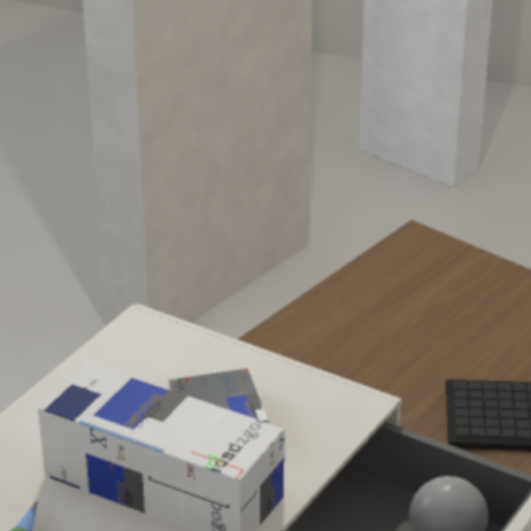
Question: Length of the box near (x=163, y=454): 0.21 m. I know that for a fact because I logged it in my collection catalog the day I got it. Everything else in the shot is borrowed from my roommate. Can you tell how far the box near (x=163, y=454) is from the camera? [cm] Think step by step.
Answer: Real span ≈ 21.0 cm, as given
Edges: (37, 409), (282, 496)
Span in the image = √((282 − 37)² + (496 − 409)²) = 260 px
Focal length ≈ 1720 px
Distance = focal length × real span / span in the image = 1720 × 21.0 / 260 = 138.9 cm
